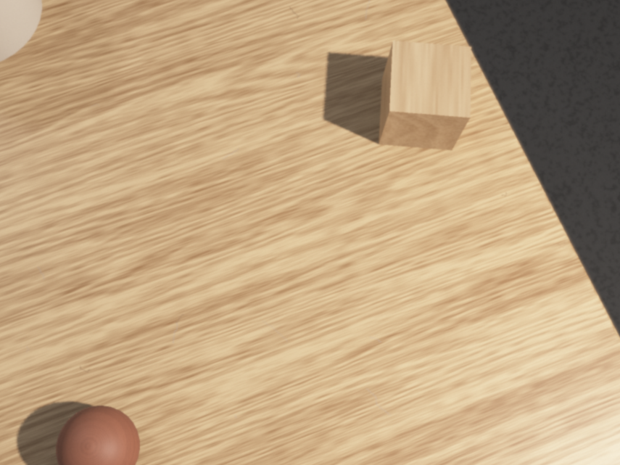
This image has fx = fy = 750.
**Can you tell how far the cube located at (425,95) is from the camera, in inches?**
16.8 inches

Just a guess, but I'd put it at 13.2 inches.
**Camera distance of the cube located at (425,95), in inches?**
16.8 inches

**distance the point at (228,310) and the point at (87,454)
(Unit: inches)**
4.4 inches

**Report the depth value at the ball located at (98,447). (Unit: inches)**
14.3 inches

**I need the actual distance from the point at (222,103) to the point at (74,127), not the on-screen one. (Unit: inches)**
3.7 inches

